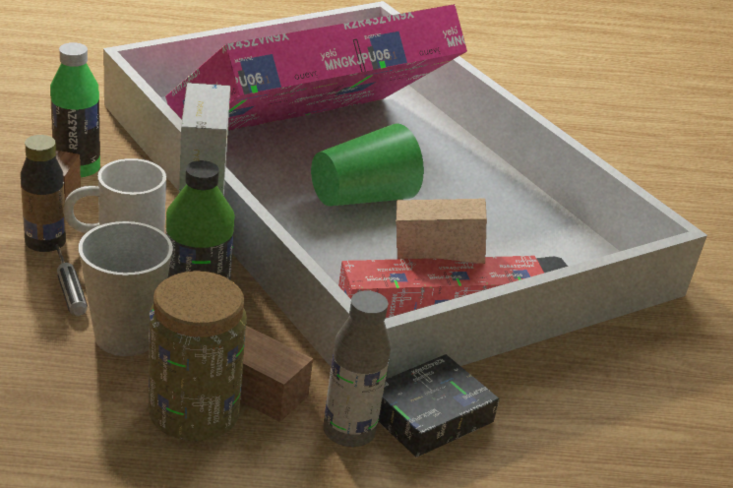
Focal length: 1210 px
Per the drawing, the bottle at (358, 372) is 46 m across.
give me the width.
46 m can't be right. It looks like about 46 mm.

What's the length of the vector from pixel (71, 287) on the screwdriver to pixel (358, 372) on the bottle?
328 mm

